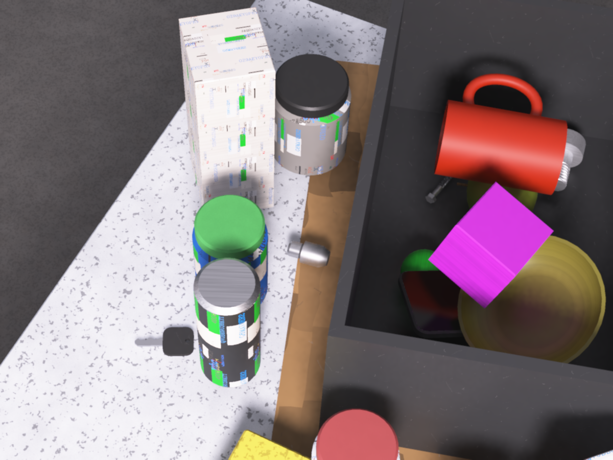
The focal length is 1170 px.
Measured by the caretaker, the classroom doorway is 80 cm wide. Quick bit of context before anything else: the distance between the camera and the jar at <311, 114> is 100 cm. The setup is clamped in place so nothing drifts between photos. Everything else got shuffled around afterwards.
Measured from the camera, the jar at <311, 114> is 100 cm away.
